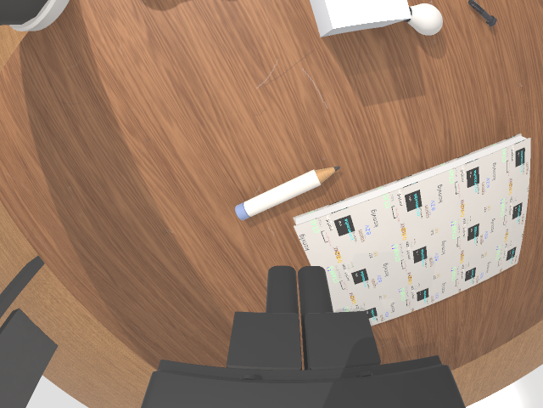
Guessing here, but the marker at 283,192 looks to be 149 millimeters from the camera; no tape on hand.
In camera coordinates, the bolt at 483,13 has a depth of 137 millimeters.
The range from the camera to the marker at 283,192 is 212 millimeters.
